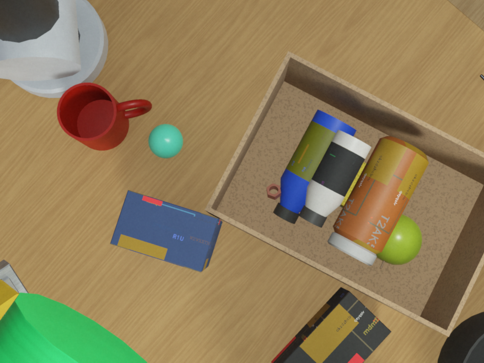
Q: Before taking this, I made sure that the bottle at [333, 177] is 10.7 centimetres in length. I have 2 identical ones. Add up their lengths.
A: 21.4 centimetres
